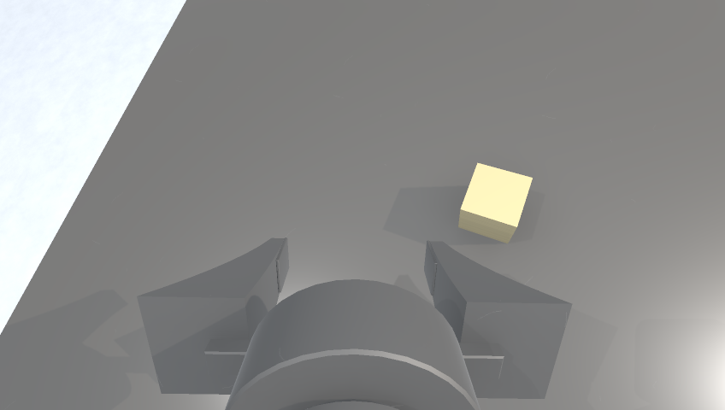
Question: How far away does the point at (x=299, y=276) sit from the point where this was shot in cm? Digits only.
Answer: 27.4

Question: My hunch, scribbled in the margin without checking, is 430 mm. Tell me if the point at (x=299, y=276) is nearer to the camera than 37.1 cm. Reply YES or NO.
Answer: YES.

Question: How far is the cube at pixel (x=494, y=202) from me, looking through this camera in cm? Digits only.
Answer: 23.2

